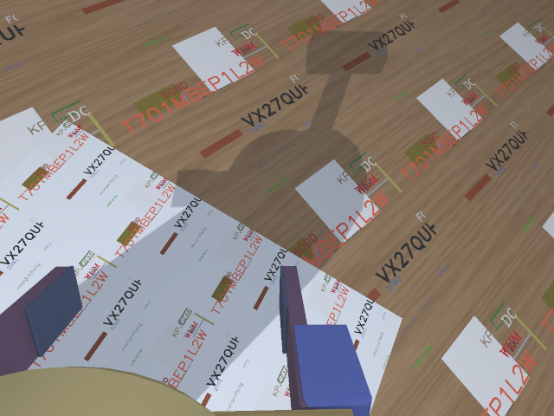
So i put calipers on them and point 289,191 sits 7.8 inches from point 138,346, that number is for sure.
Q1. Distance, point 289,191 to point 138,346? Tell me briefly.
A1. I get 7.8 inches.

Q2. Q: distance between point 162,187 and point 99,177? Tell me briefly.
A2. It comes to 2.3 inches.

